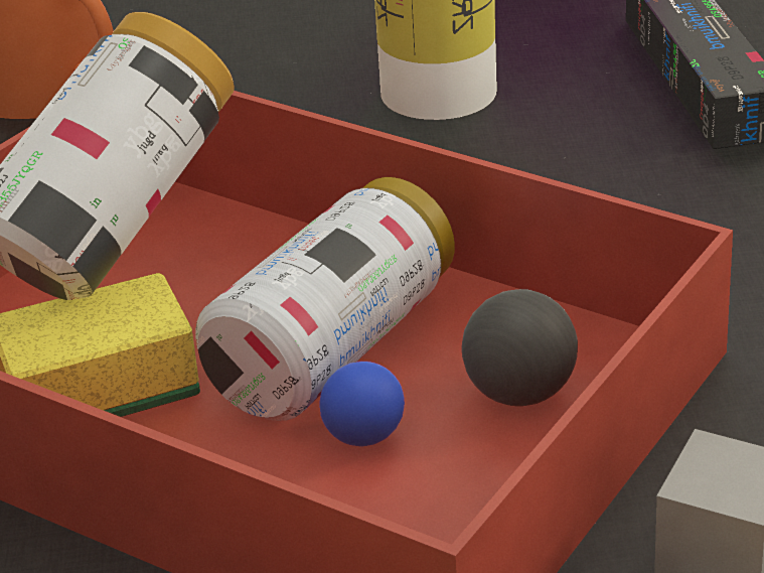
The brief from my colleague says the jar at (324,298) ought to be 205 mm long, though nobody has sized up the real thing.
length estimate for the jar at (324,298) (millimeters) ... 148
